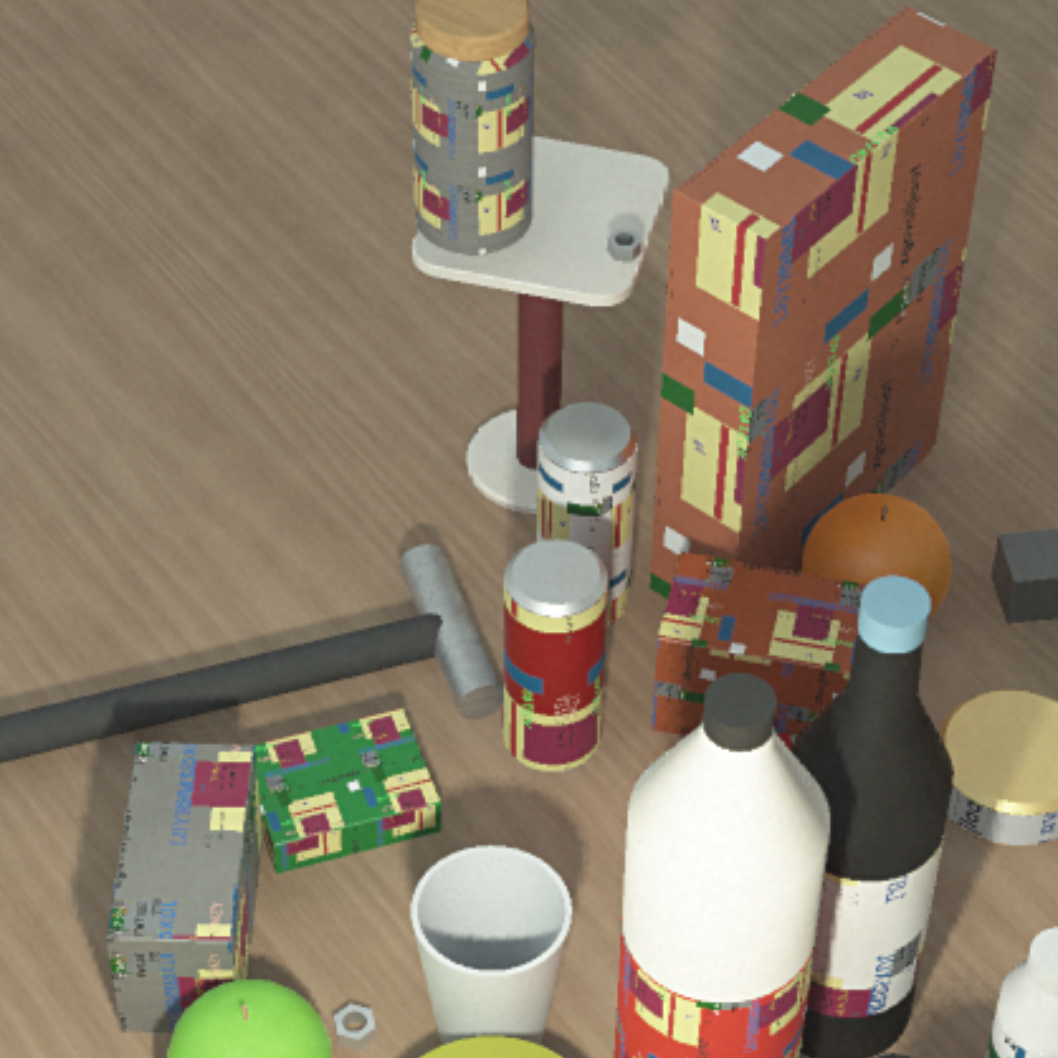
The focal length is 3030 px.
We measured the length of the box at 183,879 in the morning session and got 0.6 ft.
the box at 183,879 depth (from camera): 6.2 ft
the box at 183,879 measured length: 0.6 ft
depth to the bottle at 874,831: 5.7 ft
